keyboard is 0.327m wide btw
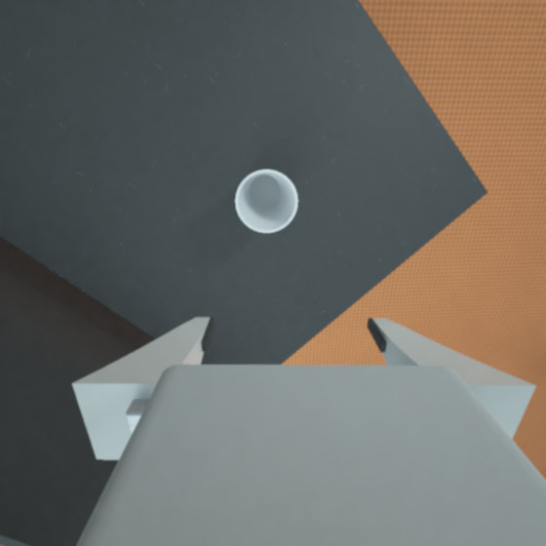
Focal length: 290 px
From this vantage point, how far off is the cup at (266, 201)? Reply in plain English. Estimated at 0.51m.
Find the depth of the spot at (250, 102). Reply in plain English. Its depth is about 0.453m.
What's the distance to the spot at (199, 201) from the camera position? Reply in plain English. Around 0.508m.
